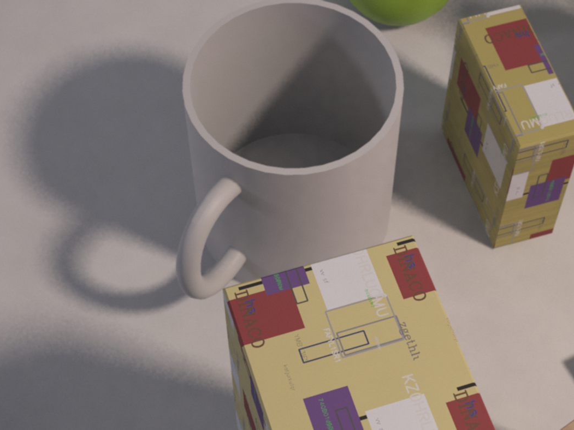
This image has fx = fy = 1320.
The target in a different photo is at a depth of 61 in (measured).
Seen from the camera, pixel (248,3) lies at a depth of 27 in.
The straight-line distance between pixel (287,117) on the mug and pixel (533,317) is 5.8 in.
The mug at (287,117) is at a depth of 24.6 in.
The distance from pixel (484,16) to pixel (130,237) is 7.5 in.
